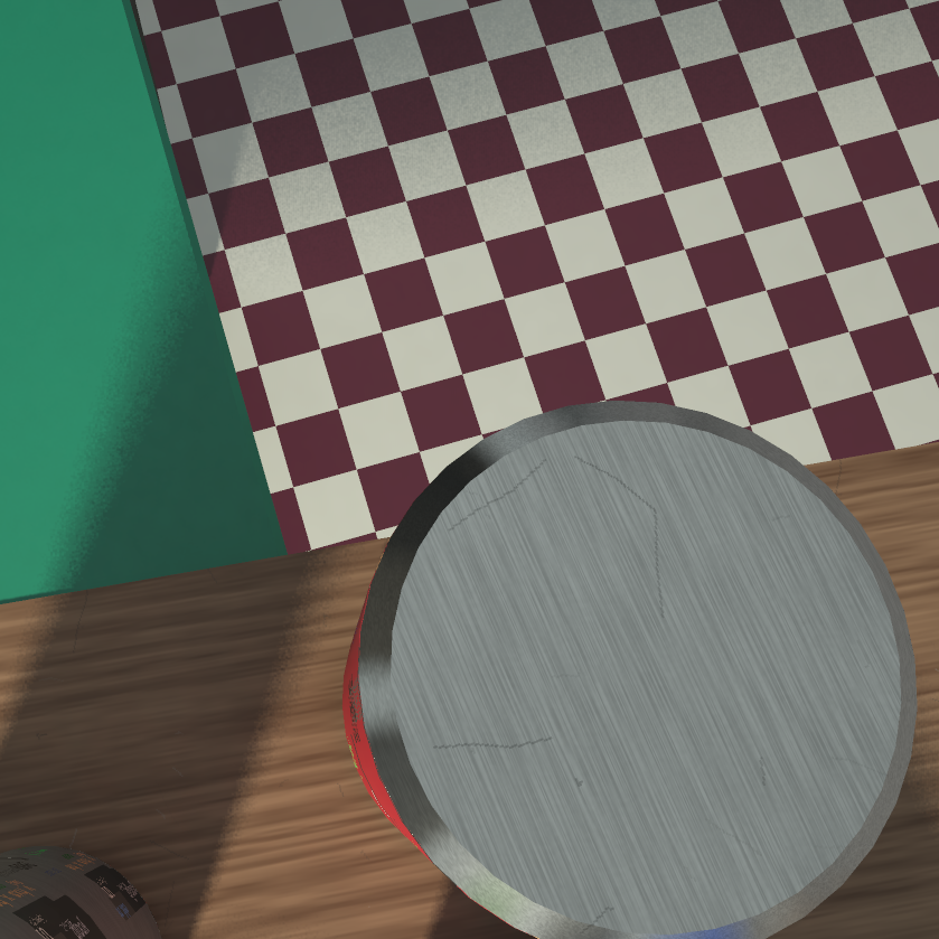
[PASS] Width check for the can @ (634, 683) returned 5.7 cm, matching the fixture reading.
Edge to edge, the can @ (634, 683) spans 5.7 cm.
